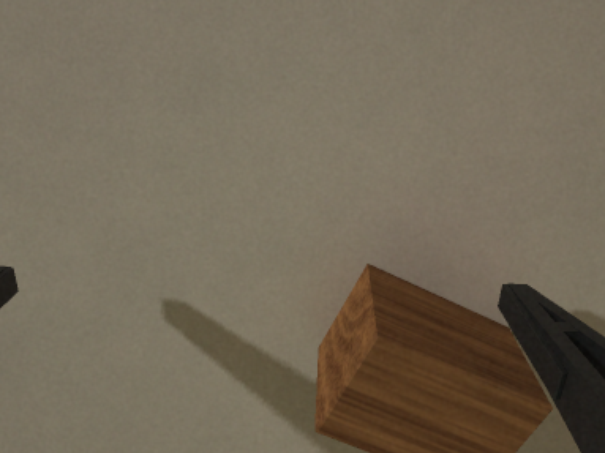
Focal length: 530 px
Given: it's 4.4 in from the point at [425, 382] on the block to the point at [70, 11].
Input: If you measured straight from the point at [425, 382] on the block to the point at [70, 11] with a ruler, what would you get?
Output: Straight line: 4.4 in.
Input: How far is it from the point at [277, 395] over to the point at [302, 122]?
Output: I get 3.2 in.
